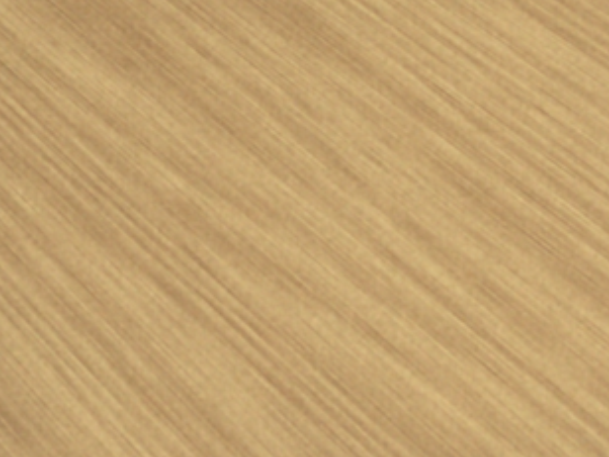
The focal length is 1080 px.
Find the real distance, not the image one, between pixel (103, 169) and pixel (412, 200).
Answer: 3.5 in.
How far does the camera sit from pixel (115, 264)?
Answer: 11.7 in.
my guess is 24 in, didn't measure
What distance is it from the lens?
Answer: 11.7 in.
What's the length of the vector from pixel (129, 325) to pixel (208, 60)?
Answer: 3.5 in.
